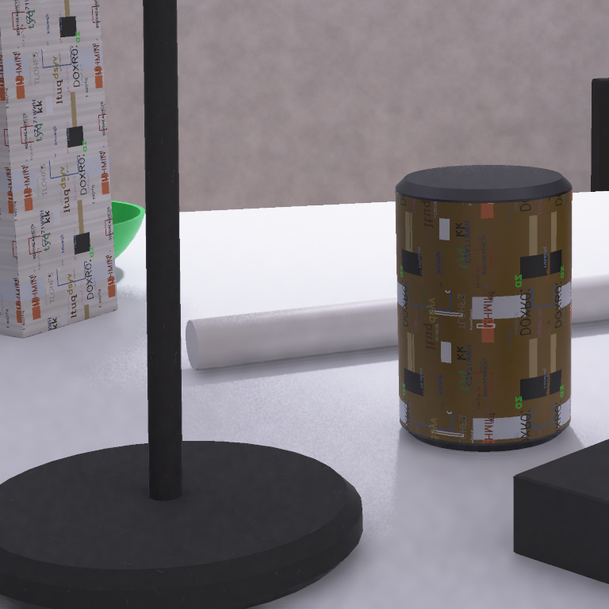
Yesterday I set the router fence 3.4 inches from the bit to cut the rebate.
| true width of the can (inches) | 2.9 |
